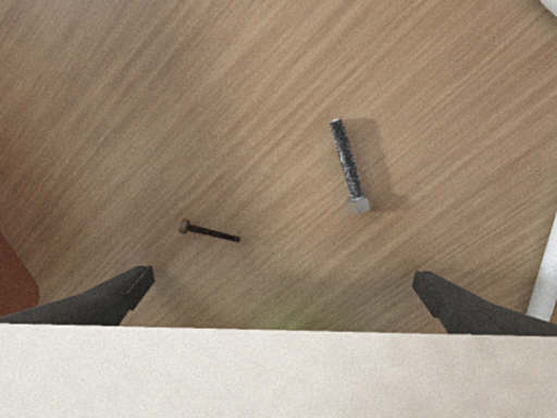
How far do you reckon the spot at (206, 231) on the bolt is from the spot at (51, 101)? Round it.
0.07 meters

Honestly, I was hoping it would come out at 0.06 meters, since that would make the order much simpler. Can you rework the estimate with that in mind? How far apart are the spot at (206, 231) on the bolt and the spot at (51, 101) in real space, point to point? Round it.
0.07 meters

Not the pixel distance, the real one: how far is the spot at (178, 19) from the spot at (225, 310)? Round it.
0.11 meters

